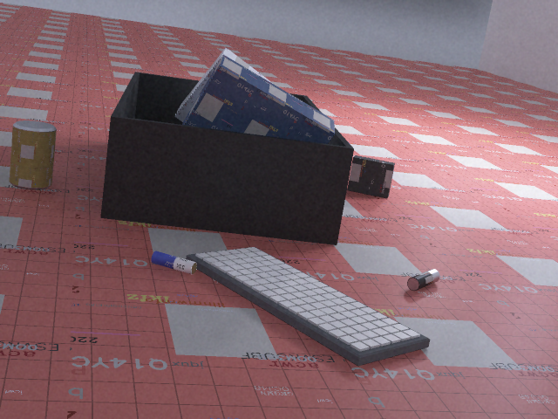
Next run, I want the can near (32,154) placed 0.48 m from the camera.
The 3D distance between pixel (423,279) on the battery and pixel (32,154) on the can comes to 0.702 m.
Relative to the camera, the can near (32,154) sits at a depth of 1.454 m.
